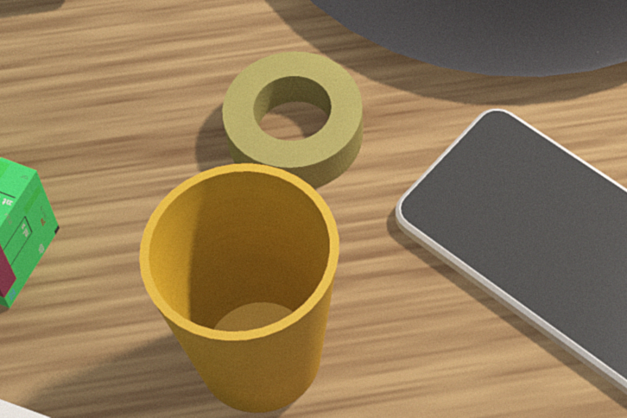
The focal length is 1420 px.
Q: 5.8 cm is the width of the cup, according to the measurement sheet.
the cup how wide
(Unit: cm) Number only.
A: 5.8
